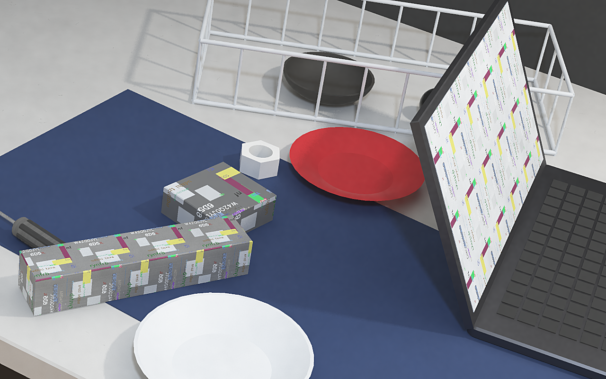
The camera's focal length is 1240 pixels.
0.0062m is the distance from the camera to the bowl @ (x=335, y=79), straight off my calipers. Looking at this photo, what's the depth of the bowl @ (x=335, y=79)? 0.0062m can't be right. It looks like about 1.458m.
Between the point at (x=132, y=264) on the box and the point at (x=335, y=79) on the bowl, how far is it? 0.488m
